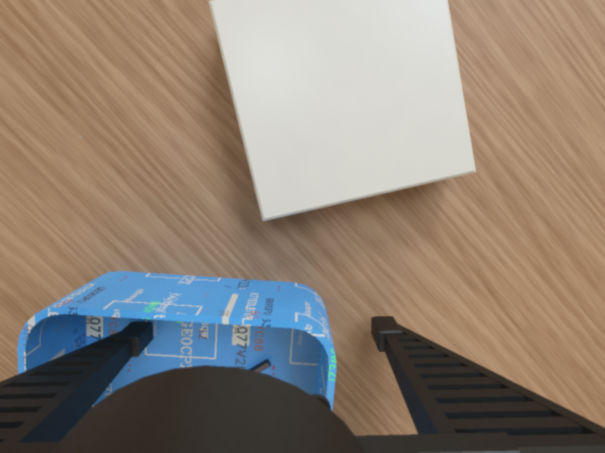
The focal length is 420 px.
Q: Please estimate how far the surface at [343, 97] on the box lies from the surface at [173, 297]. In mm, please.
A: 79 mm
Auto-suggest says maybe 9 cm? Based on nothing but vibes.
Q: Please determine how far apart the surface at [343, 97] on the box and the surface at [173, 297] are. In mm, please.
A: 79 mm
